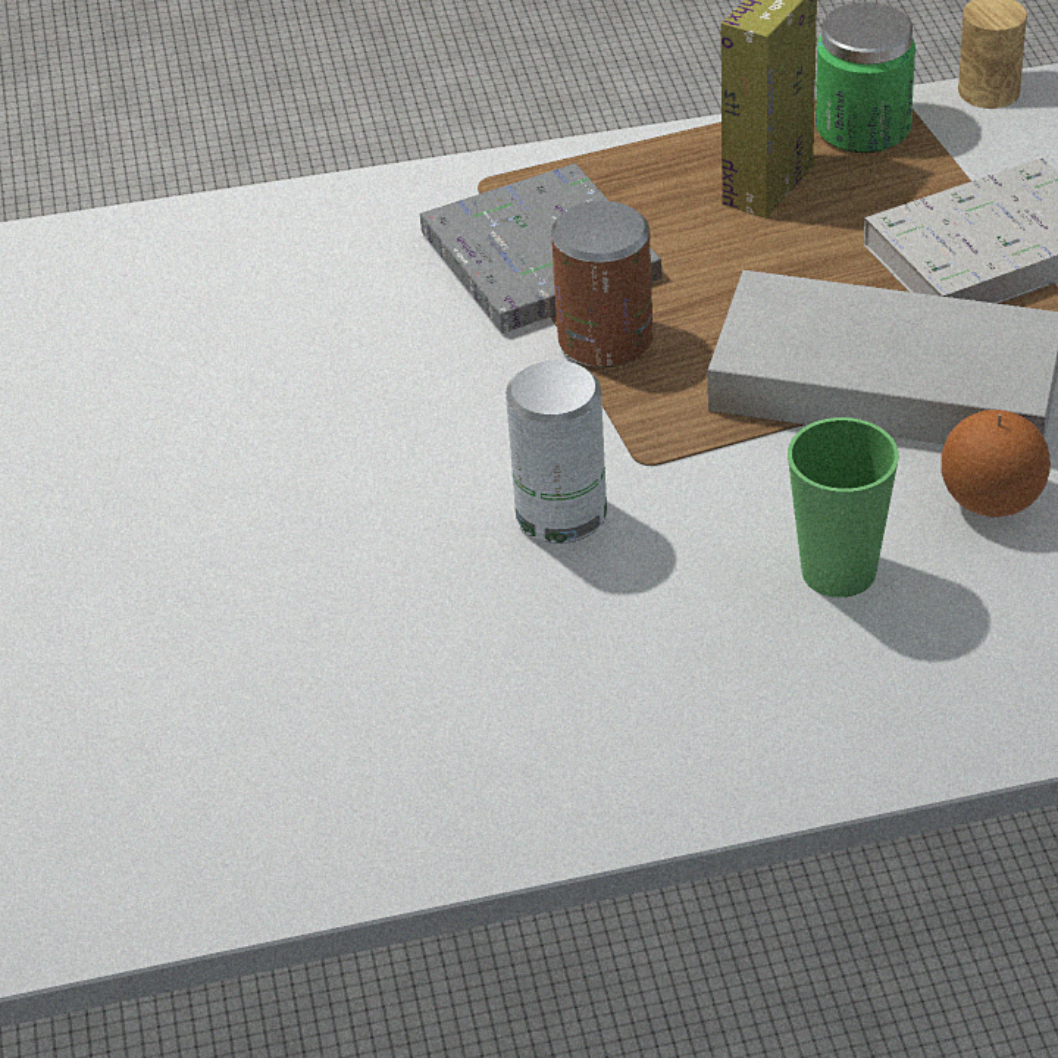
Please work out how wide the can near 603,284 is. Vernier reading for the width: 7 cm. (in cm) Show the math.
Actual size = 7.0 cm (from the question)
So the width is 7.0 cm.
